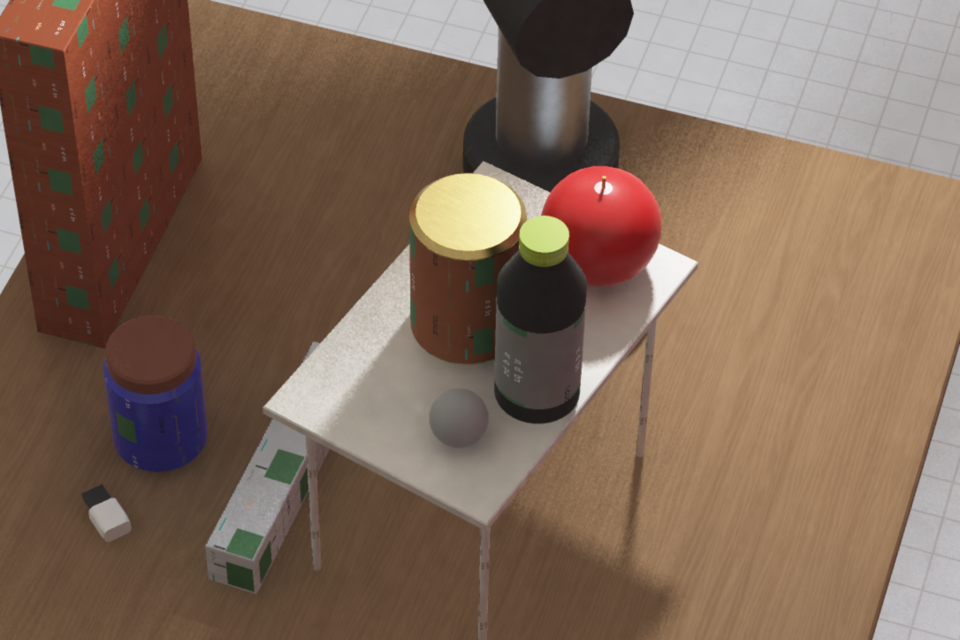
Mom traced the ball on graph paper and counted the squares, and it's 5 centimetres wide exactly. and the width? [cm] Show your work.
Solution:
Real span ≈ 5.0 cm (as stated)
So the width is 5.0 cm.
